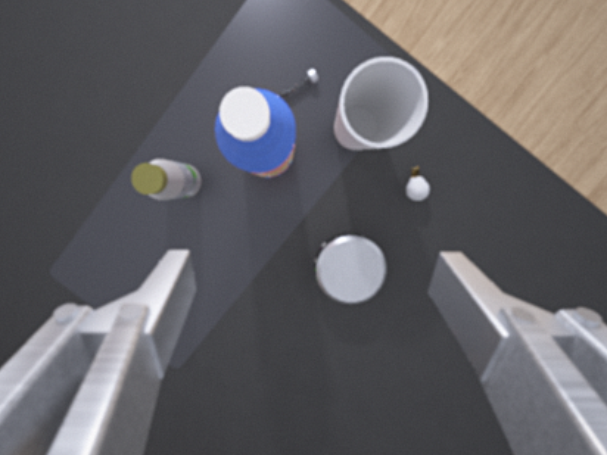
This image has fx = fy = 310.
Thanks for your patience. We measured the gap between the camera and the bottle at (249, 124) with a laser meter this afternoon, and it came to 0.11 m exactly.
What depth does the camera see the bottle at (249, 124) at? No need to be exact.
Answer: 0.11 m
